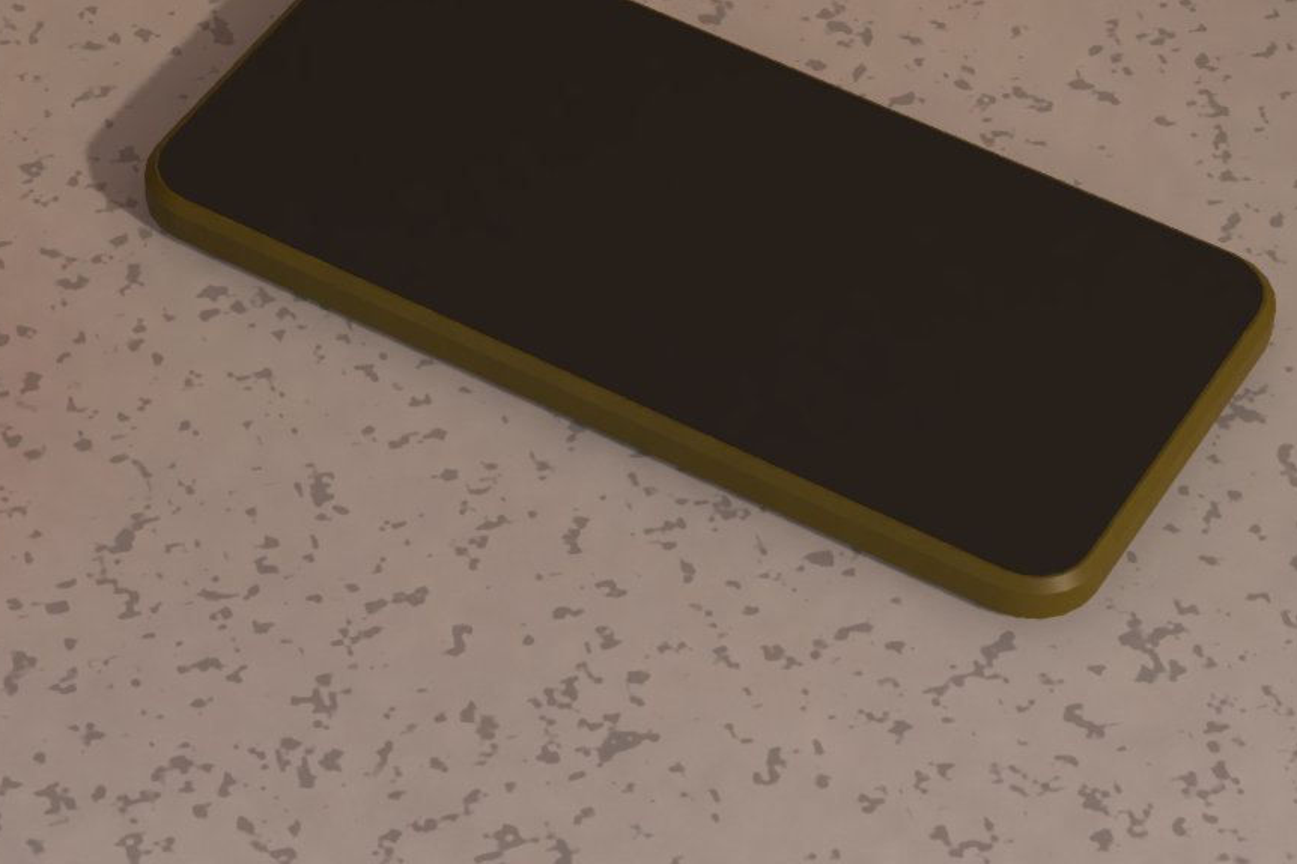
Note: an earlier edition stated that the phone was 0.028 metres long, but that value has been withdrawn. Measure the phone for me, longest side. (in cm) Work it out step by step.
Distance ≈ 70.9 cm
Endpoints: (256, 42), (1185, 464)
Size in the image = √((1185 - 256)² + (464 - 42)²) = 1020 px
Focal length ≈ 4980 px
Real size = distance · size in the image / focal length = 70.9 · 1020 / 4980 = 14.5 cm
